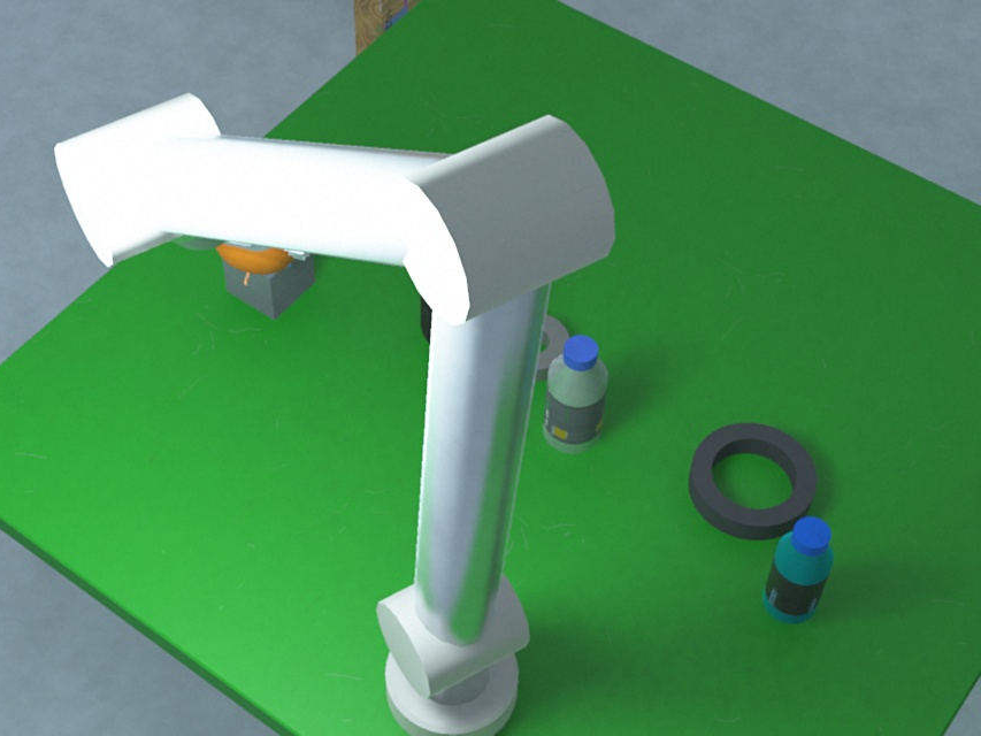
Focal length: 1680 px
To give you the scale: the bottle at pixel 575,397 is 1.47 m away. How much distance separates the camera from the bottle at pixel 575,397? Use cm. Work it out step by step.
Depth = 147.0 cm (as stated)
So the depth is 147.0 cm.
